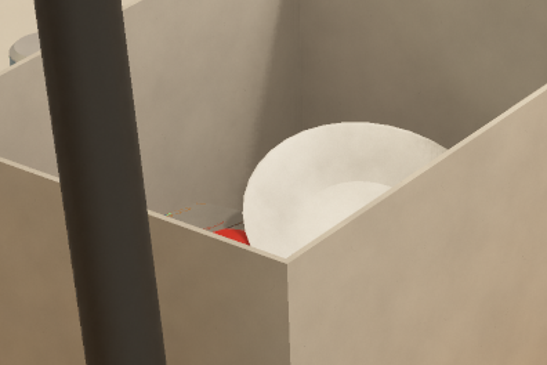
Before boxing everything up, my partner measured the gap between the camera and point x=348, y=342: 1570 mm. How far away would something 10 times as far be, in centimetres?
Going by the figure you gave, it's 1570 cm.
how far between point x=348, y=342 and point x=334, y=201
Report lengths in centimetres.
29 cm
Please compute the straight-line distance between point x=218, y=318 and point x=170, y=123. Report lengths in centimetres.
Straight line: 35 cm.
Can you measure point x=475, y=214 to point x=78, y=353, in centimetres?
Straight line: 26 cm.
